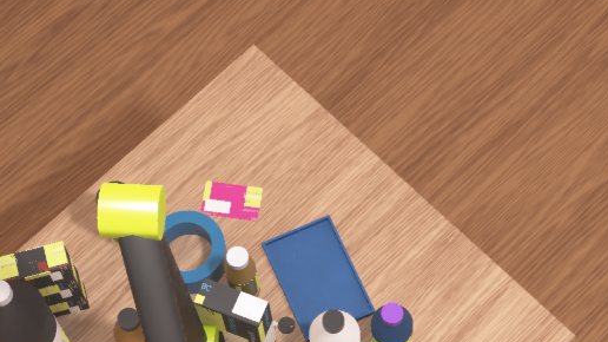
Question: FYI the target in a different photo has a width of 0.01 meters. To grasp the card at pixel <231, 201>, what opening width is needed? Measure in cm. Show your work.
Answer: Distance ≈ 239.0 cm
Edges: (229, 217), (233, 184)
Size in the image = sqrt((233 - 229)^2 + (217 - 184)^2) = 33 px
Focal length ≈ 1600 px
Physical size = distance * size in the image / focal length = 239.0 * 33 / 1600 = 4.9 cm
